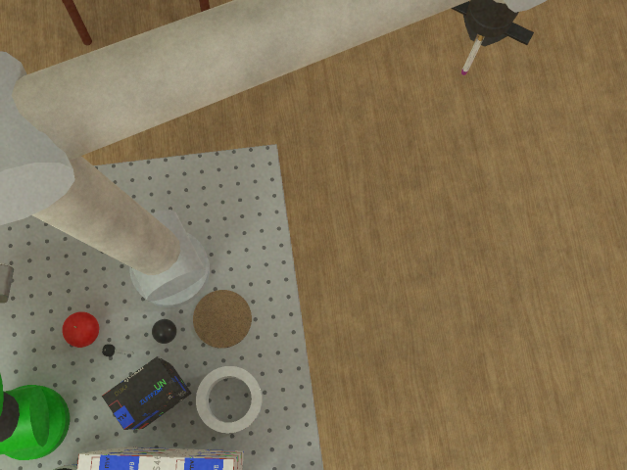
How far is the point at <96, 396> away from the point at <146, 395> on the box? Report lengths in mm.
197
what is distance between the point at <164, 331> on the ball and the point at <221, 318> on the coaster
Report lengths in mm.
106
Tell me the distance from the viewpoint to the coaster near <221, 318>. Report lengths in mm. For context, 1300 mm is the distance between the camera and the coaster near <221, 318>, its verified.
1300
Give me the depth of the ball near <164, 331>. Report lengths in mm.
1250
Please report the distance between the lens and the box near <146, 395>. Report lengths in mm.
1104
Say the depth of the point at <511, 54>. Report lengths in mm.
2351
